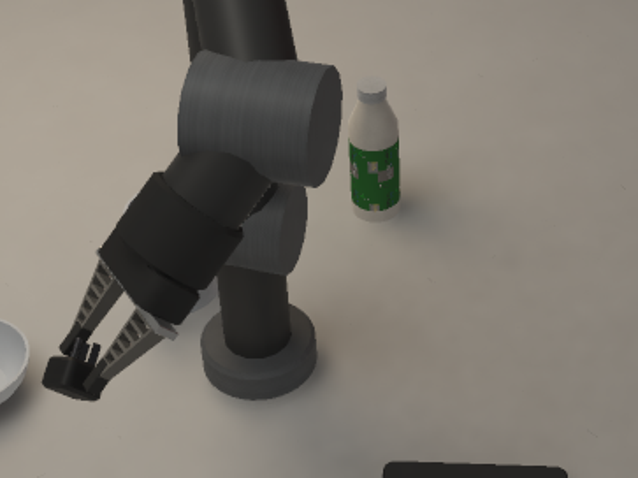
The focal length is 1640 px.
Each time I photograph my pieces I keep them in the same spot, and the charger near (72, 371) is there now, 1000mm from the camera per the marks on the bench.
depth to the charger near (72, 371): 1000mm
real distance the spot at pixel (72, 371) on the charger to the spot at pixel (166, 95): 739mm
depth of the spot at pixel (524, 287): 1454mm
